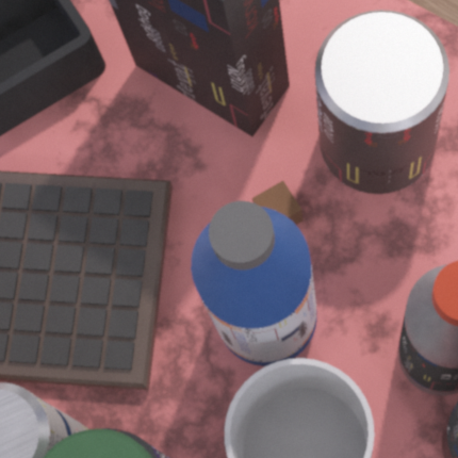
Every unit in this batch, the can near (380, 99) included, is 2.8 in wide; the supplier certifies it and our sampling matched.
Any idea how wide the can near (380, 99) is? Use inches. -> 2.8 in
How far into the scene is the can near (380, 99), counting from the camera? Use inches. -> ~24.8 in
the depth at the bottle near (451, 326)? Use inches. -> ~22.3 in
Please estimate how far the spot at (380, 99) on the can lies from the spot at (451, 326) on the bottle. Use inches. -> ~5.4 in
